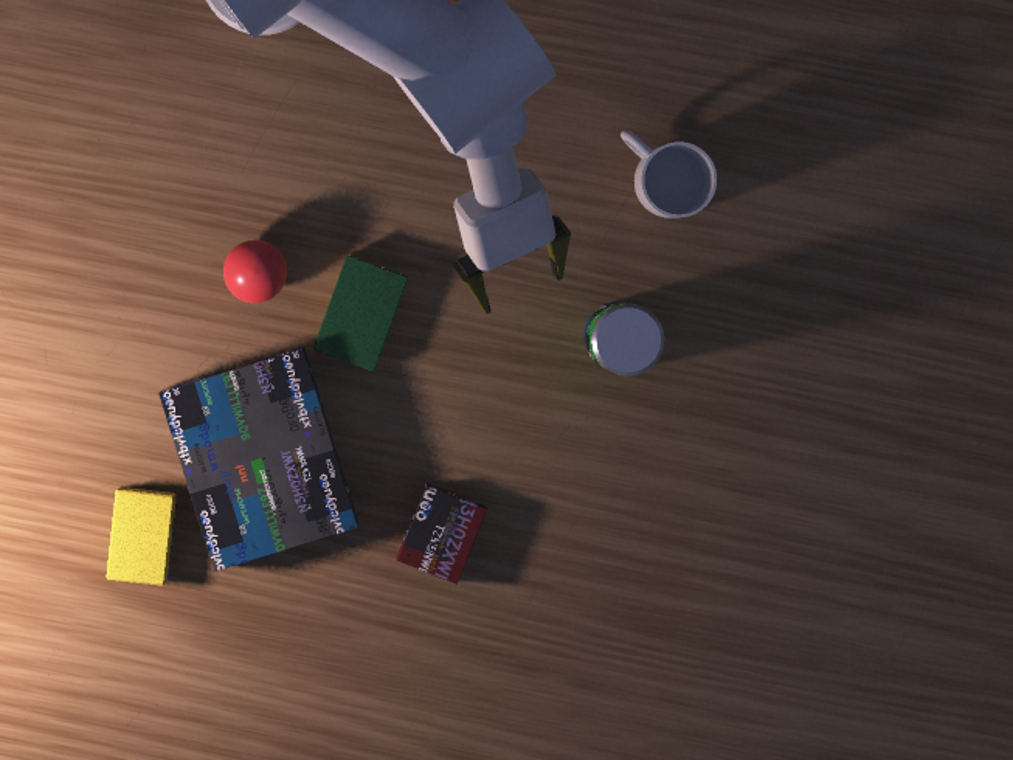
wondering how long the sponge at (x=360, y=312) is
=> 0.11 meters
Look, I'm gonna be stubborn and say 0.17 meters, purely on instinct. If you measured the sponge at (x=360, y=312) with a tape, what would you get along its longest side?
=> 0.11 meters
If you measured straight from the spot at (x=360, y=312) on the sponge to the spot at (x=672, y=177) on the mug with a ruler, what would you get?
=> 0.36 meters
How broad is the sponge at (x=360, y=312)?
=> 0.07 meters
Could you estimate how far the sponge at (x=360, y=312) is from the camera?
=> 2.64 meters
